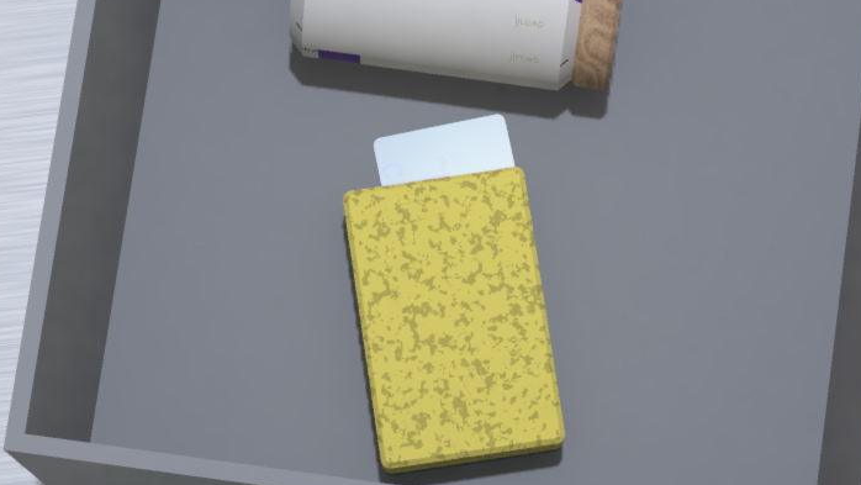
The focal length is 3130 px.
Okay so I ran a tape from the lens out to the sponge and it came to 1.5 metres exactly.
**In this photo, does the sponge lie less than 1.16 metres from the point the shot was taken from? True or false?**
false

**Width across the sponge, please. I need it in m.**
0.09 metres

